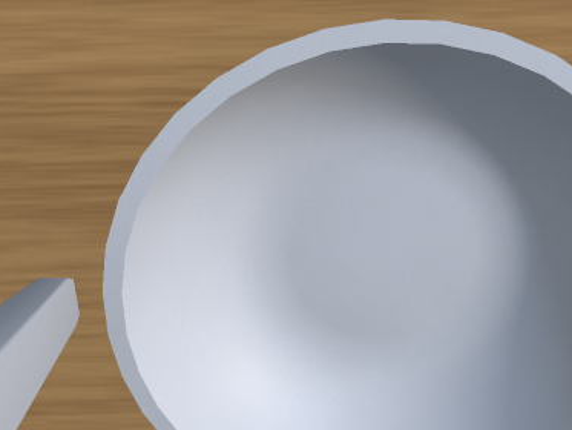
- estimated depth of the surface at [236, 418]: 5 inches
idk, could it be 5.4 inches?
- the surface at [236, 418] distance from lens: 5 inches
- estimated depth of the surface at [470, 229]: 4.9 inches
